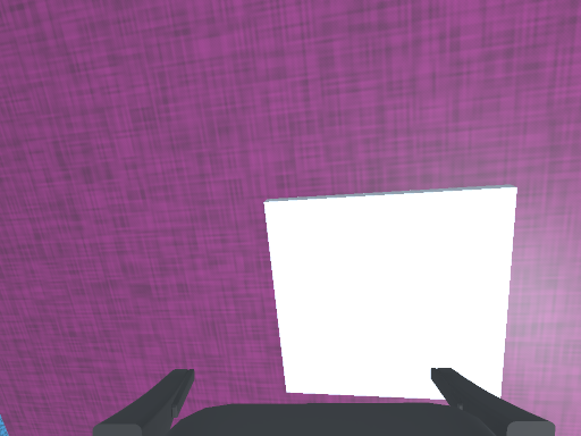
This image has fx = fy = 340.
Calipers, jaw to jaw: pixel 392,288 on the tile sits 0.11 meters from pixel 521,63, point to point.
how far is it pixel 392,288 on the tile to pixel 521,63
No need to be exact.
I get 0.11 meters.

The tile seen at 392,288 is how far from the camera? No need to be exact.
The depth is 0.17 meters.

